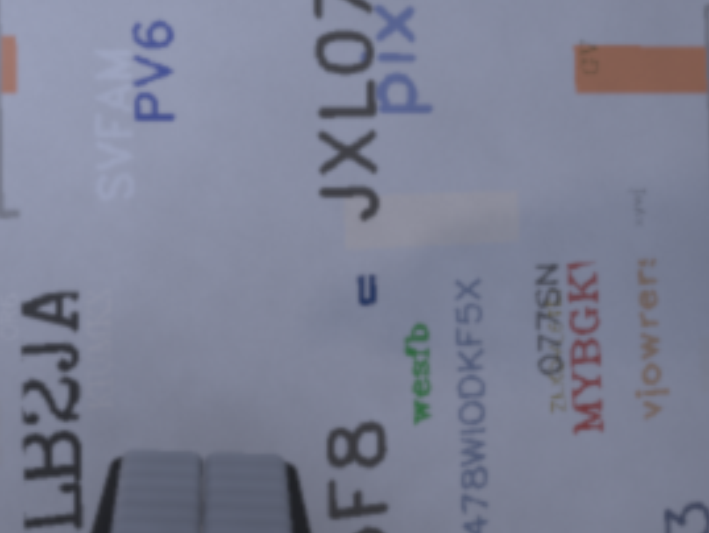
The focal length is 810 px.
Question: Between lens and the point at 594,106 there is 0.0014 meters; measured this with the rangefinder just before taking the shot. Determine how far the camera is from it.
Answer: I think there's been a mix-up: it looks like 0.162 meters, not 0.0014 meters.

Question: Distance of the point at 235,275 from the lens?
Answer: 0.137 meters

